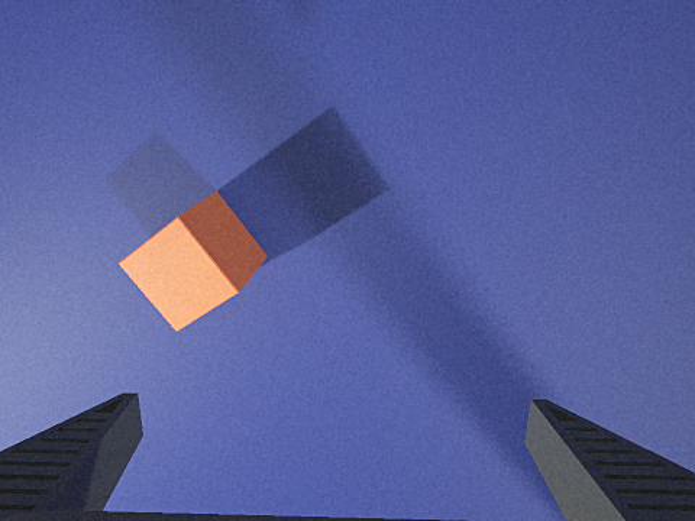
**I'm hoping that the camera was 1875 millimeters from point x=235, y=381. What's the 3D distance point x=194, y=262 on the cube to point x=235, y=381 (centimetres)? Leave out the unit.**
12.3

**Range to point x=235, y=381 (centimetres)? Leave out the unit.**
33.1

